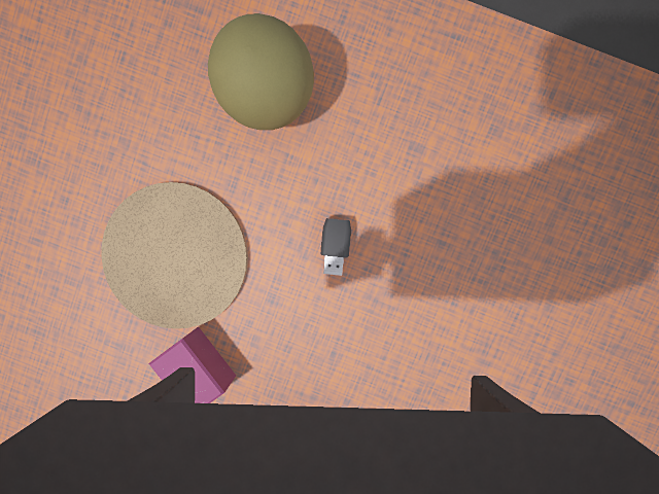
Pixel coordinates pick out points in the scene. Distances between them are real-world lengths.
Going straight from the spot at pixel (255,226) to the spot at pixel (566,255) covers 20.1 cm.
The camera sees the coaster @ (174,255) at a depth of 22.1 cm.
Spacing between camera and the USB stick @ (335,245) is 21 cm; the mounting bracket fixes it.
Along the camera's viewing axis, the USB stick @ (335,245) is 21 cm out.
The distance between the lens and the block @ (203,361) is 20.7 cm.
